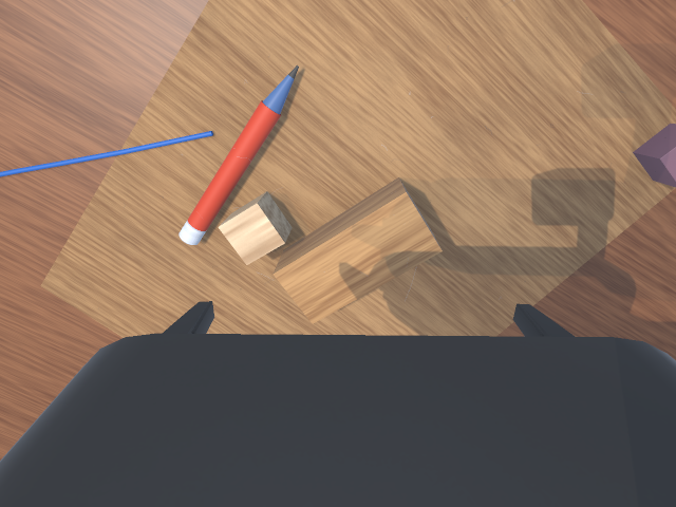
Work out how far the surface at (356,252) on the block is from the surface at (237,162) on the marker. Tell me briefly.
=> roughly 0.098 m
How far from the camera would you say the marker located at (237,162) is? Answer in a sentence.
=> The marker located at (237,162) sits about 0.258 m away.
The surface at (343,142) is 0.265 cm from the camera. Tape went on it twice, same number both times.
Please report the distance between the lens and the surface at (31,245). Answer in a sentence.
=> The surface at (31,245) sits about 0.305 m away.
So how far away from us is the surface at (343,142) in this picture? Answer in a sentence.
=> I think there's been a mix-up: it looks like 0.265 m, not 0.265 cm.
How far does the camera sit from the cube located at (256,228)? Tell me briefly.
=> Somewhere near 0.258 m.
